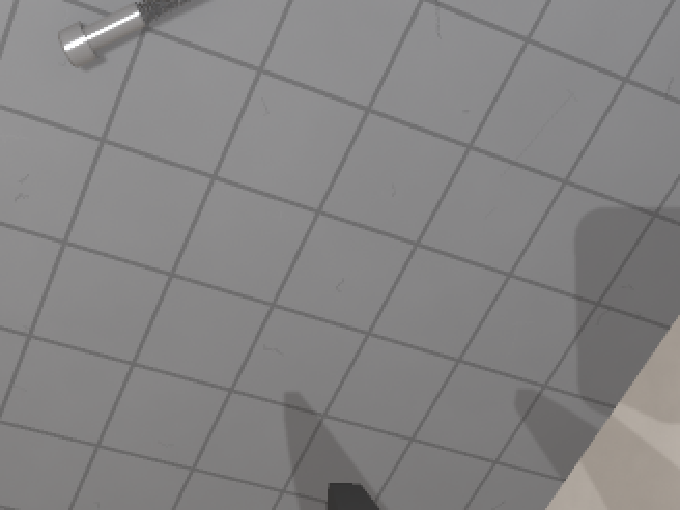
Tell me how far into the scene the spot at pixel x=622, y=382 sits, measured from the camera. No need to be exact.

Roughly 19 inches

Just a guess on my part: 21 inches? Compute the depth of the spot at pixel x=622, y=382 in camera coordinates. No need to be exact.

Roughly 19 inches

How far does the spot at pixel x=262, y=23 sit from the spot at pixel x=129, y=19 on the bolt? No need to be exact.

Roughly 2 inches

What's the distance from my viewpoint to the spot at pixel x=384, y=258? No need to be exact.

Roughly 16 inches

